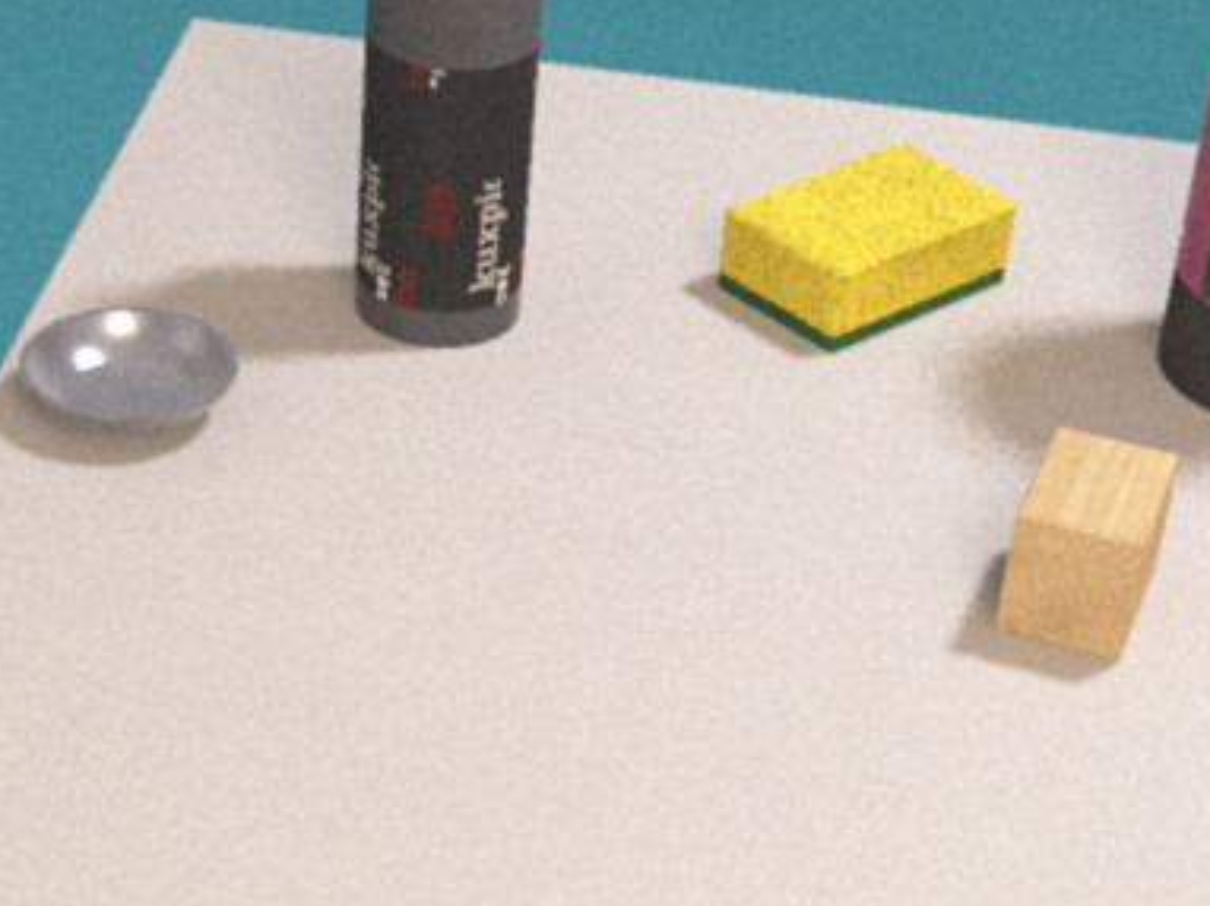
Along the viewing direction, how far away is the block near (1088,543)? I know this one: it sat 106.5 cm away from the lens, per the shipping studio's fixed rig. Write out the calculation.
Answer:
Distance from the camera = 106.5 cm (as stated)
No estimate is needed, so the answer is 106.5 cm.
